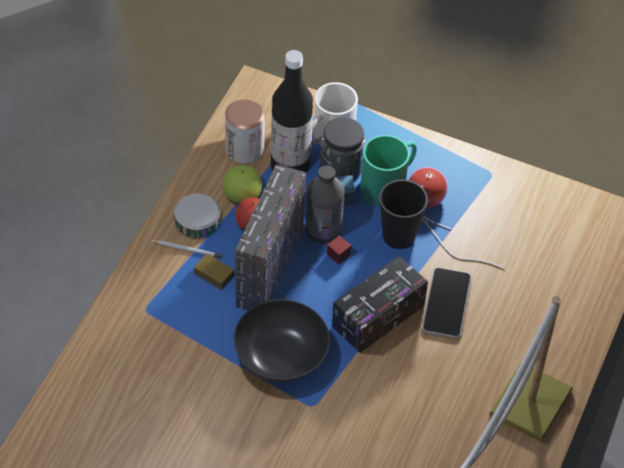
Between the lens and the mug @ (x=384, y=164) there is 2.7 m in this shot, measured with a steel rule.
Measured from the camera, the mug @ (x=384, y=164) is 2.7 m away.
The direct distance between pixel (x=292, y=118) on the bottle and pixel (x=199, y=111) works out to 1.2 m.
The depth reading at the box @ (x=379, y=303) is 2.49 m.
